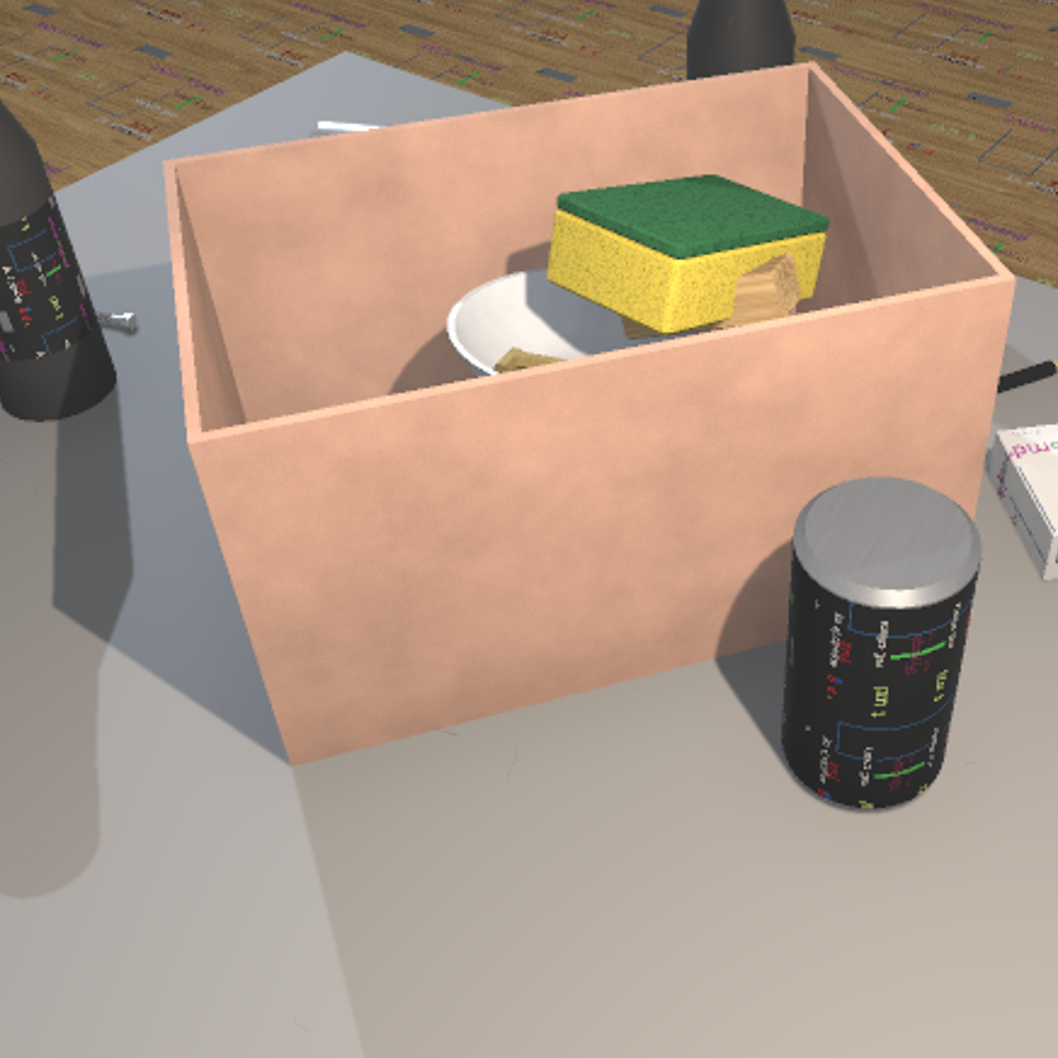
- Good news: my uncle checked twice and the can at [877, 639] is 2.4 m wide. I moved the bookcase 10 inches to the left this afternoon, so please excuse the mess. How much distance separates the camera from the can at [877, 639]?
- Roughly 18.6 inches.
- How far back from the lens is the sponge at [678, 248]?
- I'd estimate 21.2 inches.
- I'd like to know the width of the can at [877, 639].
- 2.4 m can't be right. It looks like about 2.4 inches.
